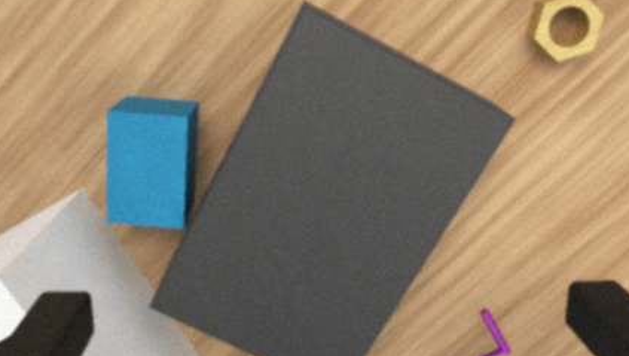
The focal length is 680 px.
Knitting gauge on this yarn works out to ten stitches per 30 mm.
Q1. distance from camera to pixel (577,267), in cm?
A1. Approximately 25.4 cm

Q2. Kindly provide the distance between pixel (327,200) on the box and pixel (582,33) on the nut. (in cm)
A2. Approximately 9.8 cm

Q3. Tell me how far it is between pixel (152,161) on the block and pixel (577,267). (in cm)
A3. Approximately 15.7 cm

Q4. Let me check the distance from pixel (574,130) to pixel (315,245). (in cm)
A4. Approximately 9.9 cm

